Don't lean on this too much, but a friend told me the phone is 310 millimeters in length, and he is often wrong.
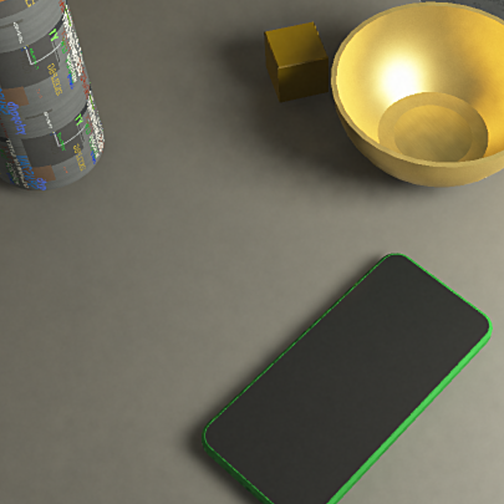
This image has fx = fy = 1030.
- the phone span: 146 millimeters
